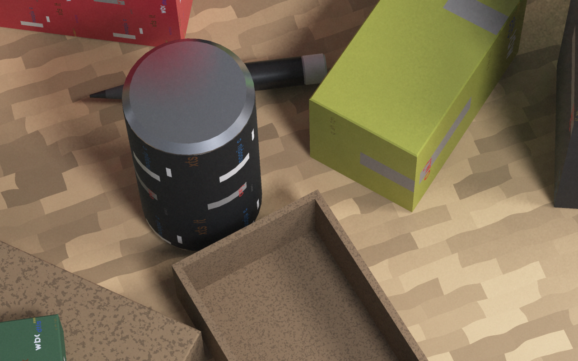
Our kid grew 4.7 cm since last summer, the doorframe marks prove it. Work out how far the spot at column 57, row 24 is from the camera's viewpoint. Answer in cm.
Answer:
110.6
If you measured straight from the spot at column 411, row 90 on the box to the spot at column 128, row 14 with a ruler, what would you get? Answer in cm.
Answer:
17.2
